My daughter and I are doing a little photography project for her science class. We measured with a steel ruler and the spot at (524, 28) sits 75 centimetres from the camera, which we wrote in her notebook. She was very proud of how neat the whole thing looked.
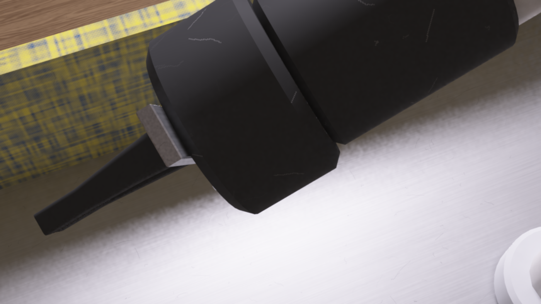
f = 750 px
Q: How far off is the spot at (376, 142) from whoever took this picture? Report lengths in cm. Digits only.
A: 68.6
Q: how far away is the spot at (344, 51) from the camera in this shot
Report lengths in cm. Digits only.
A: 24.5
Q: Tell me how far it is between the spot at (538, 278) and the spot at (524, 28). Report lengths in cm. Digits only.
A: 28.4
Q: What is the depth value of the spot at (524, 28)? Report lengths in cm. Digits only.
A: 75
